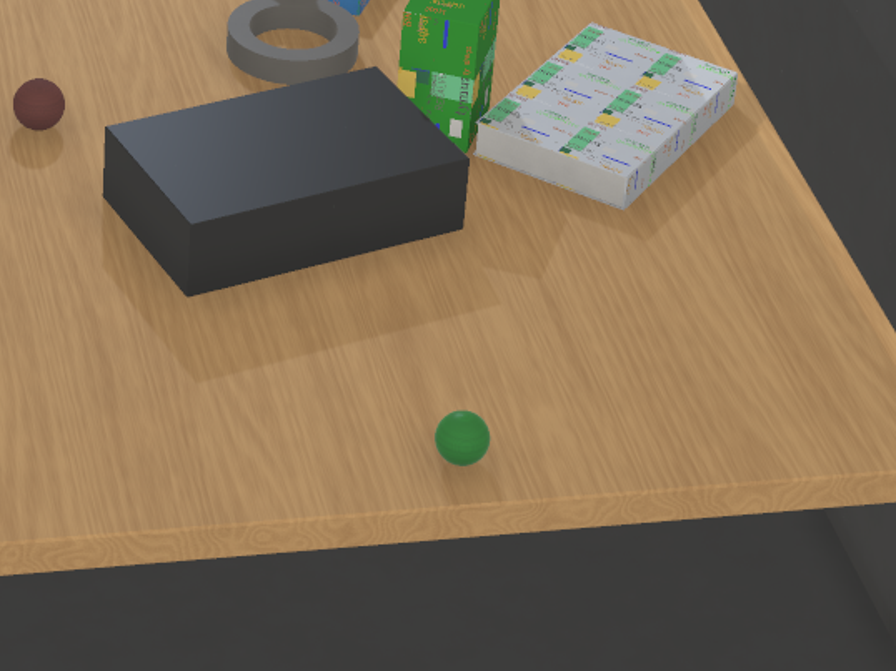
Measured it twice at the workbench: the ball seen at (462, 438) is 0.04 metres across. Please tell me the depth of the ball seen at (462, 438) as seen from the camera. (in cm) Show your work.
Physical size = 4.0 cm (from the question)
Endpoints: (435, 437), (488, 437)
Size in pixels = 488 - 435 = 53 px
Focal length ≈ 3490 px
Depth = focal length × physical size / size in pixels = 3490 × 4.0 / 53 = 263.4 cm
